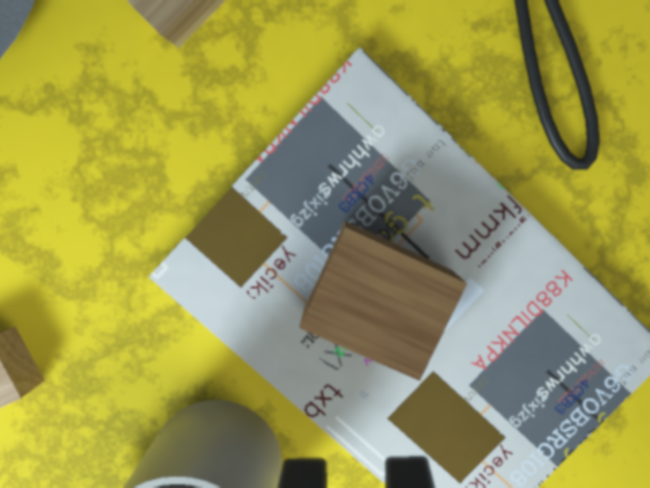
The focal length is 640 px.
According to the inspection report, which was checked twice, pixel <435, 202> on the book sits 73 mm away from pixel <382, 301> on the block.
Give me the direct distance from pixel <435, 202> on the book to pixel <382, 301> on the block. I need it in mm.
73 mm
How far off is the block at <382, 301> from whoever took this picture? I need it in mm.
334 mm
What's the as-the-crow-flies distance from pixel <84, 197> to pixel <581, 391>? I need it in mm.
321 mm
